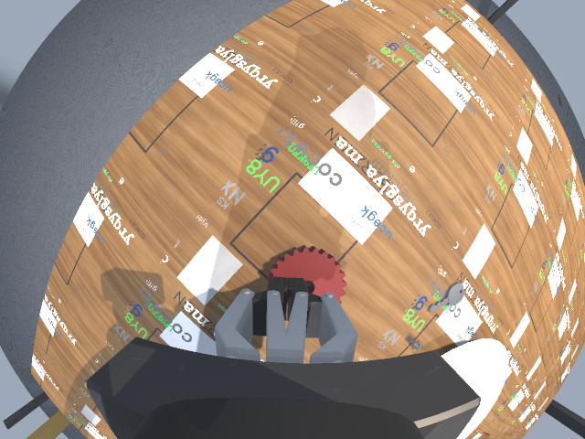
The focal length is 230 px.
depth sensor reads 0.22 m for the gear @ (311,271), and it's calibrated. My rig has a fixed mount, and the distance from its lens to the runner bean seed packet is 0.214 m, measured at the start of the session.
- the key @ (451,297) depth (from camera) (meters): 0.246
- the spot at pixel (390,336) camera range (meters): 0.247
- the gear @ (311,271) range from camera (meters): 0.22
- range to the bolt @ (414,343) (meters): 0.242
